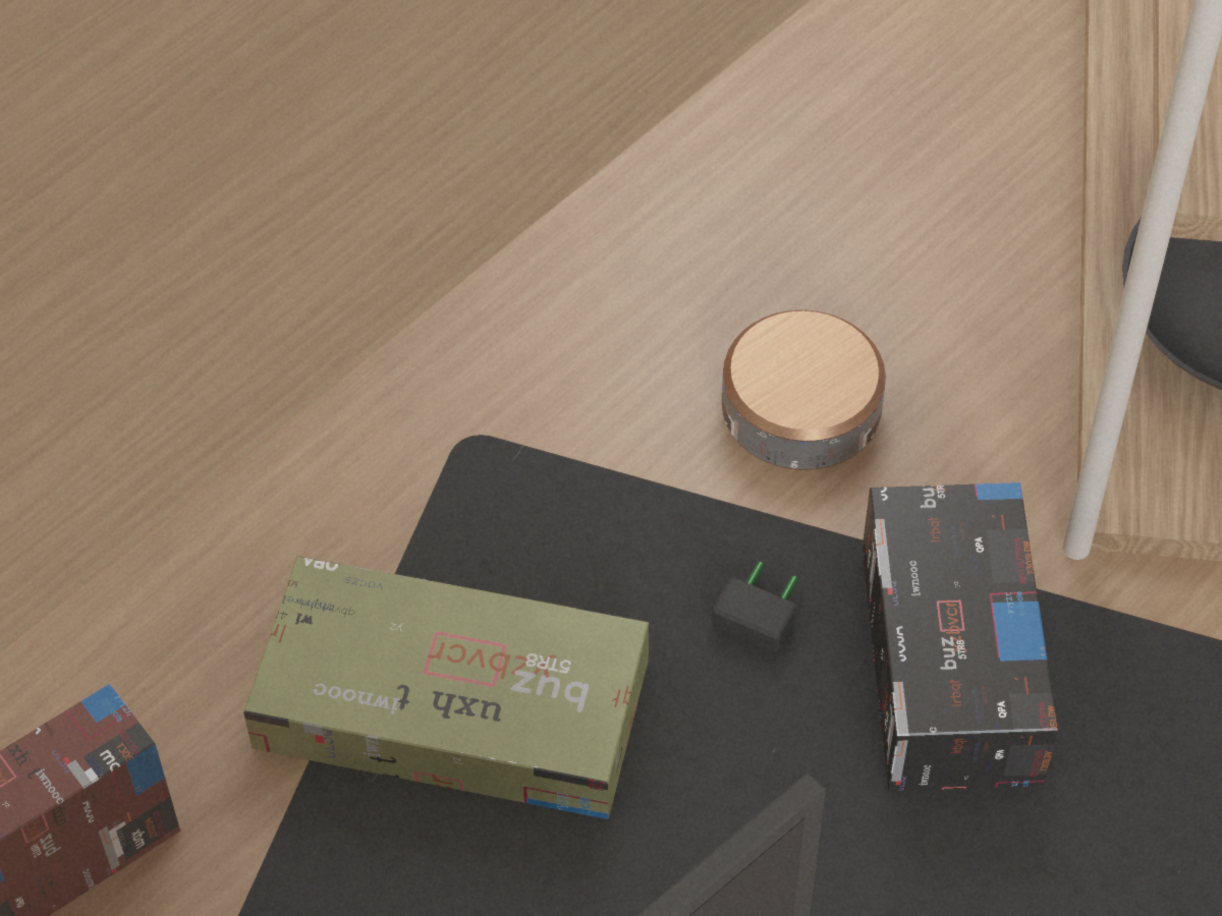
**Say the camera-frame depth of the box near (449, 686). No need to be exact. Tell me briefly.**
Depth: 1.3 m.

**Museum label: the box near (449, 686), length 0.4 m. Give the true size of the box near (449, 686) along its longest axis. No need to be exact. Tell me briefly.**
0.4 m, as you mentioned.

